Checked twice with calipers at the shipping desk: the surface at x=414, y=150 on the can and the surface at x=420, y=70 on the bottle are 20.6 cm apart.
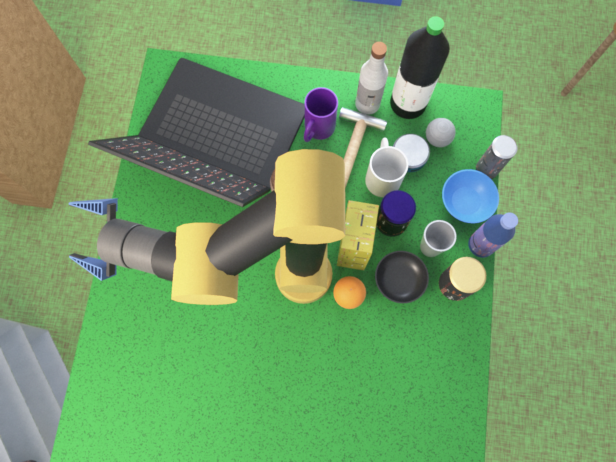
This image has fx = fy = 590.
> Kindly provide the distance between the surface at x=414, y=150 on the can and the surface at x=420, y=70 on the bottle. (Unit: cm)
20.6 centimeters
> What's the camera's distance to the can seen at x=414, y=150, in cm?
133.8 centimeters
